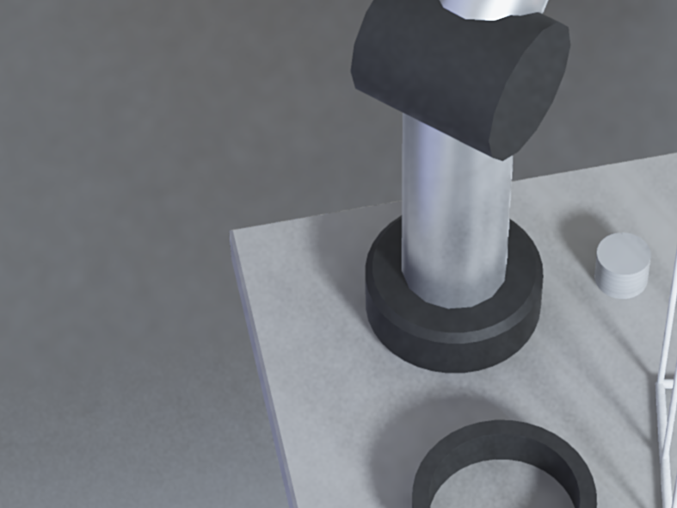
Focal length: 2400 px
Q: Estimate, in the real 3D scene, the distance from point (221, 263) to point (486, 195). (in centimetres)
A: about 103.9 cm
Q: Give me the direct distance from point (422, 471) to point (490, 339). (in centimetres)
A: about 8.7 cm
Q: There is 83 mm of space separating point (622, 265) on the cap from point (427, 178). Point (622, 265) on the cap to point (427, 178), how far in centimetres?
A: 8.3 cm
